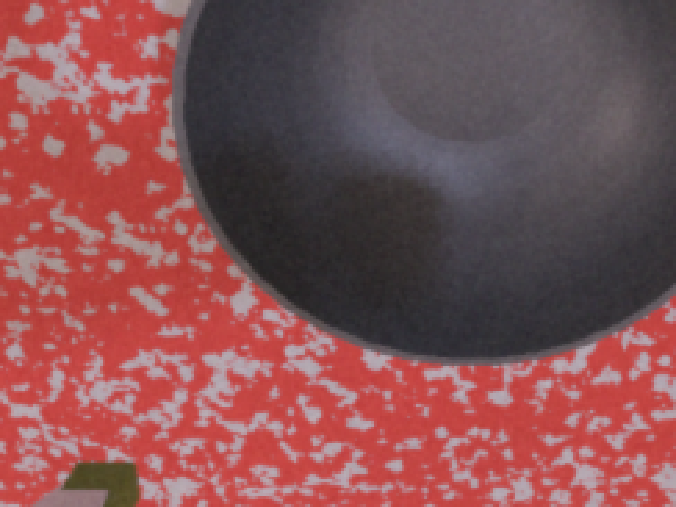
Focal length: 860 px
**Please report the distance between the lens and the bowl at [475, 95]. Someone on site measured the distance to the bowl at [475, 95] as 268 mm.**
268 mm

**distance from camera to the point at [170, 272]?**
approx. 329 mm

